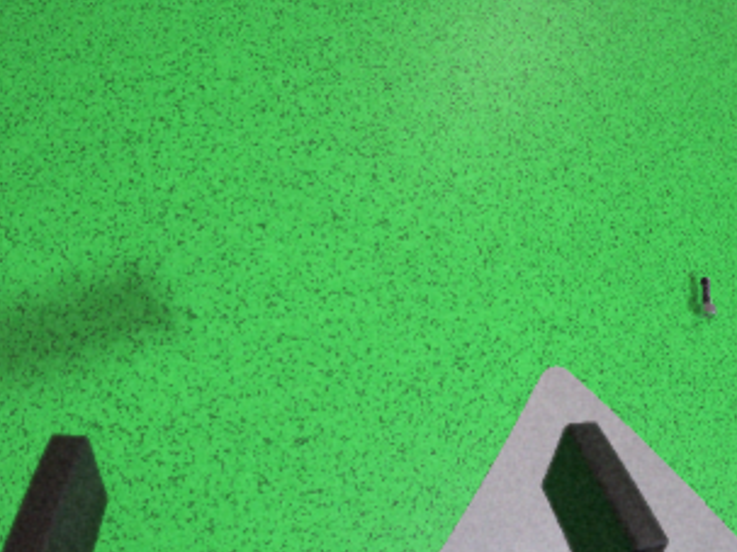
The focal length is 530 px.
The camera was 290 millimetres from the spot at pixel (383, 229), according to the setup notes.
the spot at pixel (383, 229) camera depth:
290 millimetres
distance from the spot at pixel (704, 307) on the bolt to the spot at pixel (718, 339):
35 millimetres
